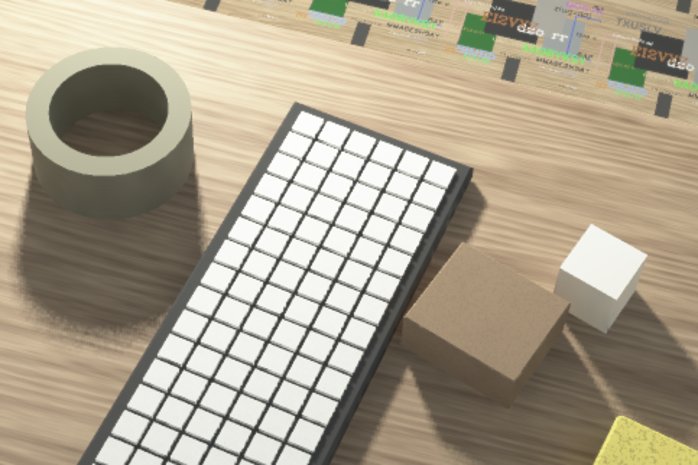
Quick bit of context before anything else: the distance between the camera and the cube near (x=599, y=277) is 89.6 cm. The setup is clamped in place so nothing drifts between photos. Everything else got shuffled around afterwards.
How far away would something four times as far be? 358.4 cm.
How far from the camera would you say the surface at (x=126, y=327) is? ~90.7 cm.
